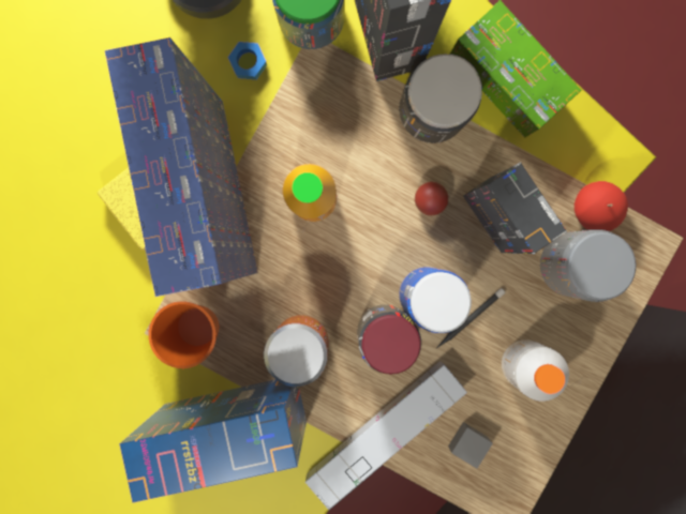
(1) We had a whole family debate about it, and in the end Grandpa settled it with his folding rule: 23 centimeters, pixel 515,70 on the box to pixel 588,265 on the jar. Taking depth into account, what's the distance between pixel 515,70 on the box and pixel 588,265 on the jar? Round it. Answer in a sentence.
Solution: I'll go with the given 23 centimeters.
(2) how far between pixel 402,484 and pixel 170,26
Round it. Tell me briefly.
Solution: Straight line: 118 centimeters.
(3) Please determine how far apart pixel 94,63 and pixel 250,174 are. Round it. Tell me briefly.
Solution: Straight line: 23 centimeters.
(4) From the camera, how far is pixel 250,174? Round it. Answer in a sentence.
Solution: It's 99 centimeters away.
